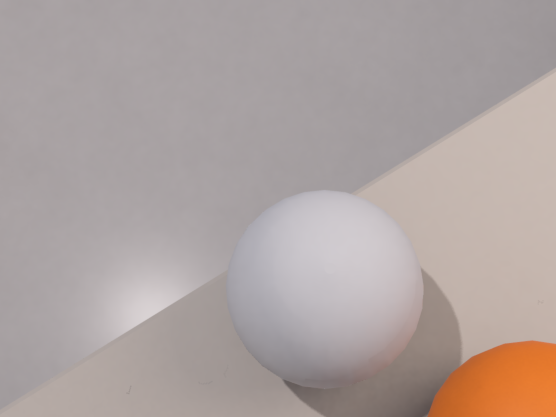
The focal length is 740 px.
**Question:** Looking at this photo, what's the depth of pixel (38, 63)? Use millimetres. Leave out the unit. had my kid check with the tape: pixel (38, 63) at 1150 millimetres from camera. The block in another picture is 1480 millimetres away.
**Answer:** 1150

